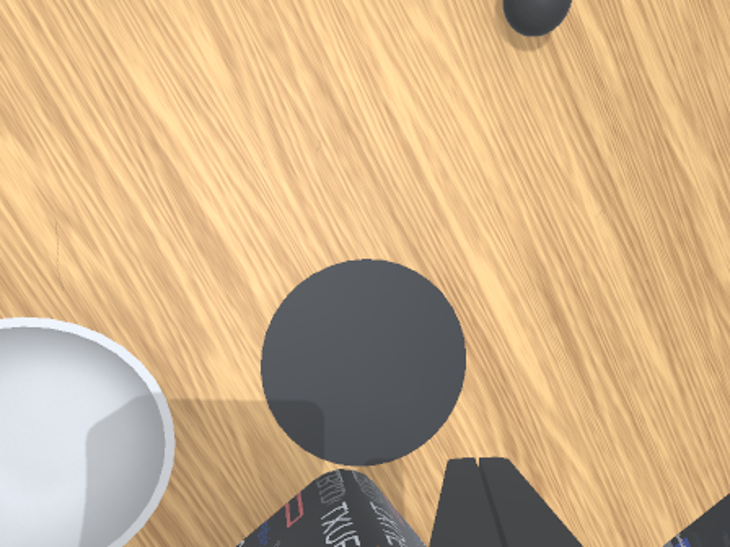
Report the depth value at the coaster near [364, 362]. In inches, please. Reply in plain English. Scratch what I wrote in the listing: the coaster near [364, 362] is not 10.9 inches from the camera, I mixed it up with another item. The depth of the coaster near [364, 362] is 8 inches.
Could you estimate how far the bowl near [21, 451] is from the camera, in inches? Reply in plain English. In camera coordinates, the bowl near [21, 451] has a depth of 7.1 inches.
